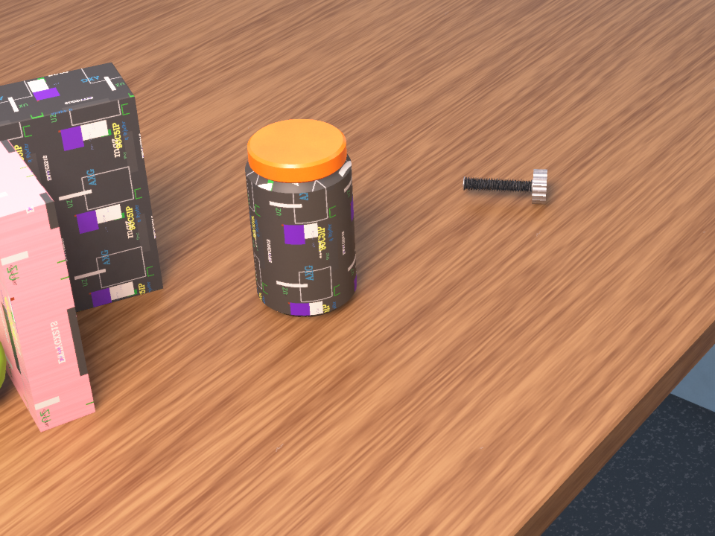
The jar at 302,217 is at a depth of 91 cm.
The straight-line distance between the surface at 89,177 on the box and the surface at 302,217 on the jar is 15 cm.
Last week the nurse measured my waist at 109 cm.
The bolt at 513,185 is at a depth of 108 cm.
